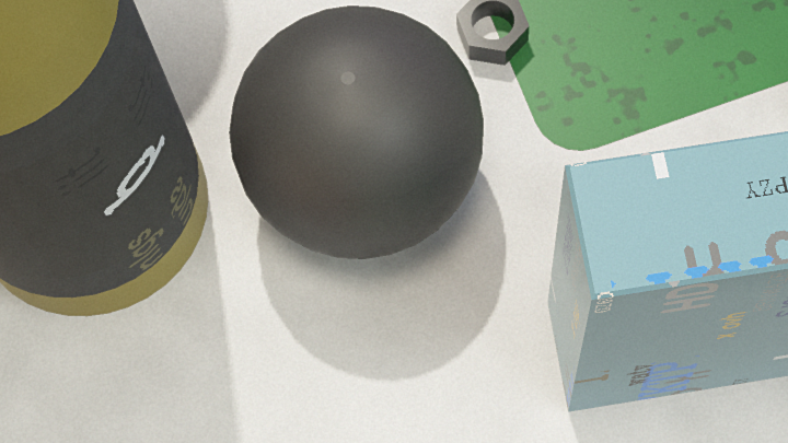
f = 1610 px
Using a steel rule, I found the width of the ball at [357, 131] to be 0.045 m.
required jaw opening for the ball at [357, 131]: 0.045 m.
